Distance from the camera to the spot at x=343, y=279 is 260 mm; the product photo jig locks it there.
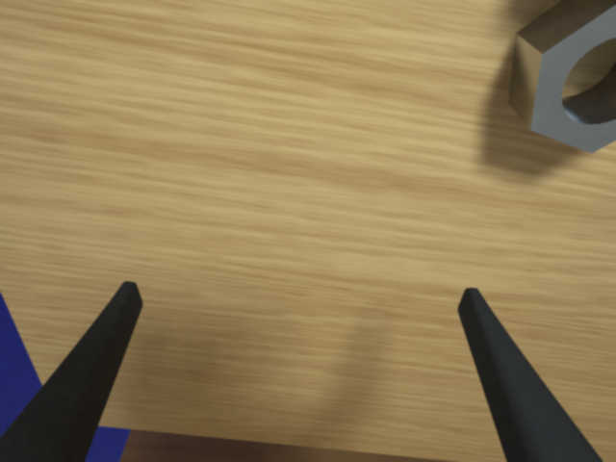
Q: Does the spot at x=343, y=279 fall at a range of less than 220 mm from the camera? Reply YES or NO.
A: NO.
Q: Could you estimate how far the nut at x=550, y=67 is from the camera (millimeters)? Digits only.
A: 152
